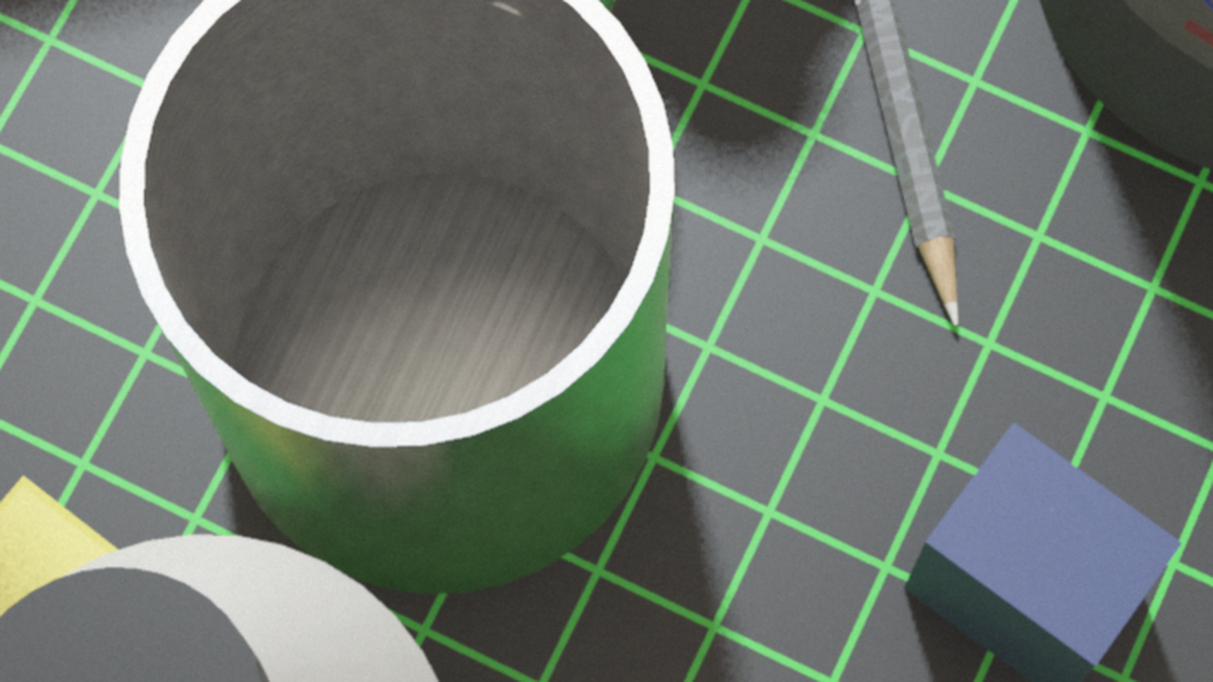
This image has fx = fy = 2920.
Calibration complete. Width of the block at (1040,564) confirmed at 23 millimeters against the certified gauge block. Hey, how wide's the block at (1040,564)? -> 23 millimeters
